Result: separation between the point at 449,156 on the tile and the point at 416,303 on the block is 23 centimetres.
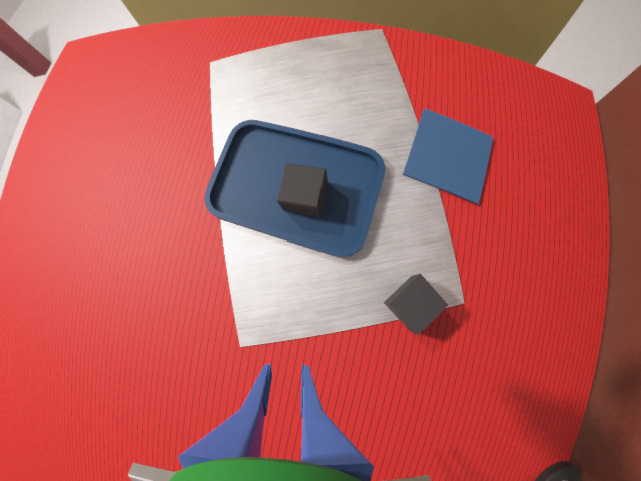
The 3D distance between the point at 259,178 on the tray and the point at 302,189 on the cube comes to 9.6 centimetres.
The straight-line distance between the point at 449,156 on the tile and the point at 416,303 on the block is 23 centimetres.
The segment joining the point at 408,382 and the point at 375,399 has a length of 5.2 centimetres.
